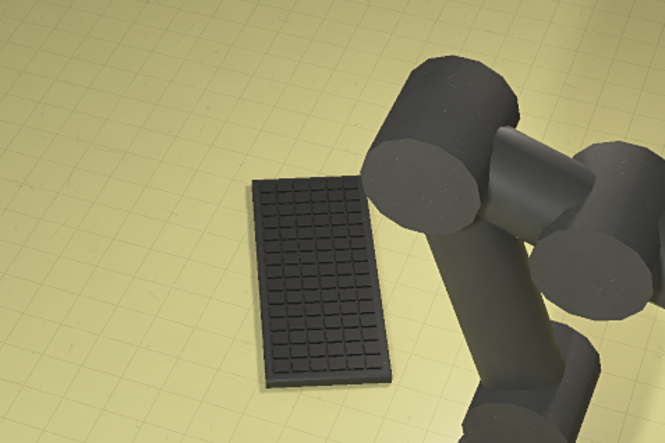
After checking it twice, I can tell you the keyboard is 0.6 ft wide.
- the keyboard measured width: 0.6 ft
